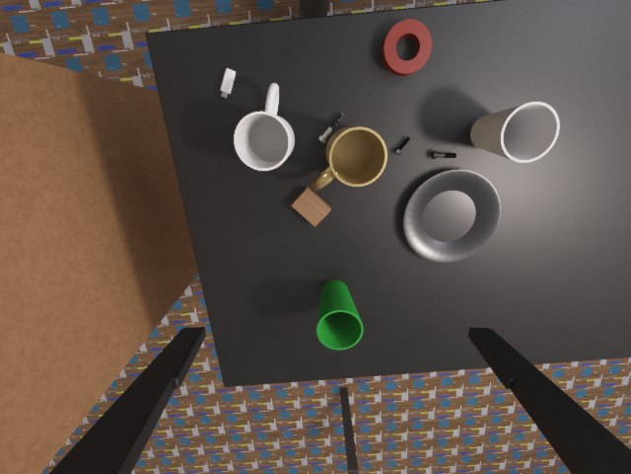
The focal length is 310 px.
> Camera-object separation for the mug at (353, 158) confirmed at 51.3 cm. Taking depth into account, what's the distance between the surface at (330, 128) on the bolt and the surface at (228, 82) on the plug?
Roughly 16.8 cm.
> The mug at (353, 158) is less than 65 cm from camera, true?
Yep.
